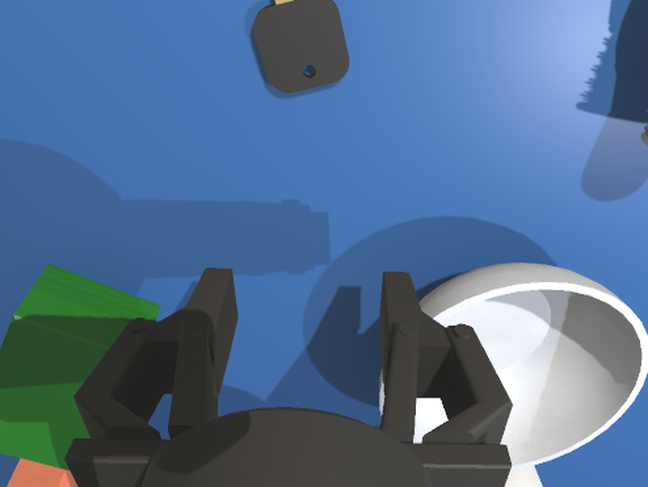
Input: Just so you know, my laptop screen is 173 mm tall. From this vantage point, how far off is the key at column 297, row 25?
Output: It's roughly 156 mm from the lens.
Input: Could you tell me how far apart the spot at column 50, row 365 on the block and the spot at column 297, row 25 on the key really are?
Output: Close to 141 mm.
